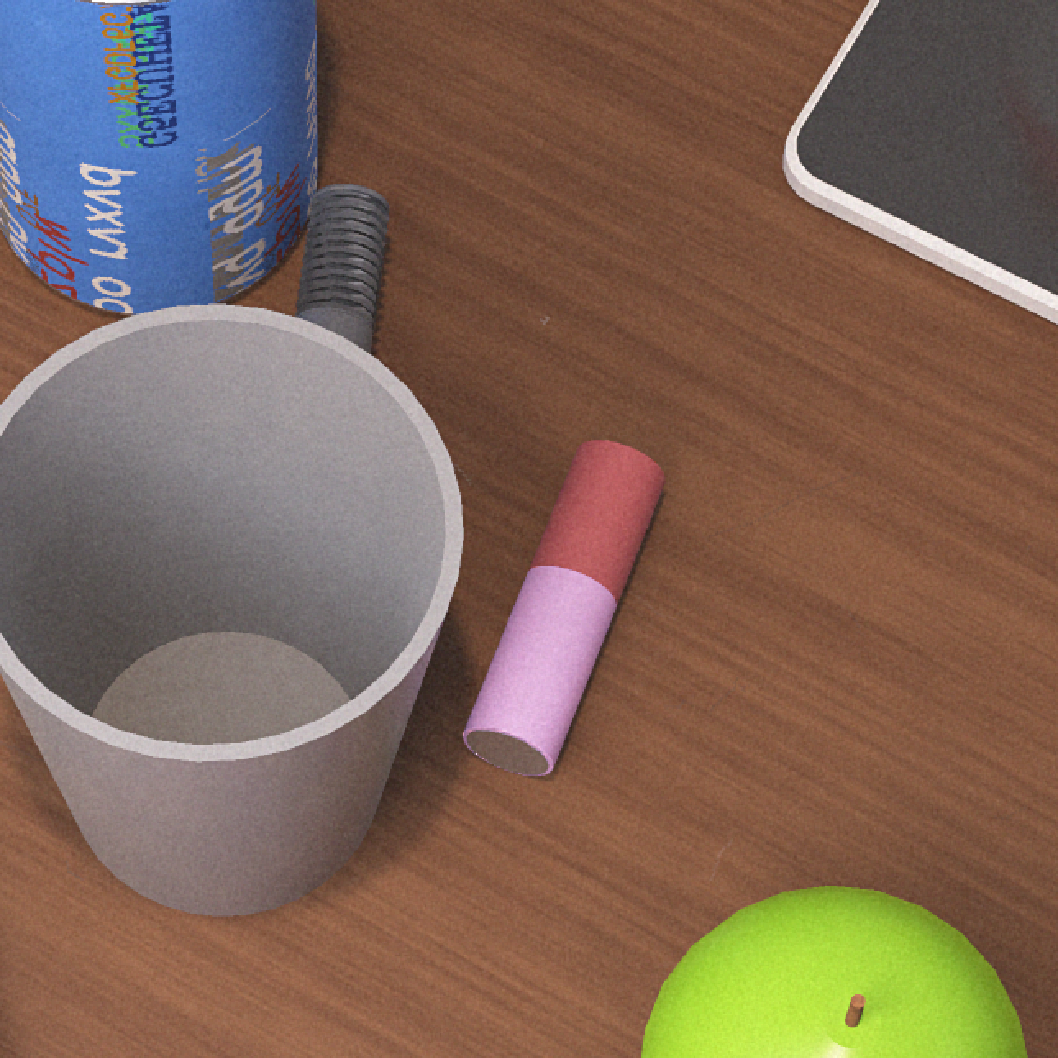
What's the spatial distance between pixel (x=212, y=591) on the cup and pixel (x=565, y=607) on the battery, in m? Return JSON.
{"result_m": 0.067}
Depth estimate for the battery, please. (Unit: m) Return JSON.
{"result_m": 0.843}
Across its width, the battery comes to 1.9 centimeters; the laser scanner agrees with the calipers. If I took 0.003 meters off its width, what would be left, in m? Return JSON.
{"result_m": 0.016}
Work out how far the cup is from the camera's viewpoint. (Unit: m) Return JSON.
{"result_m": 0.904}
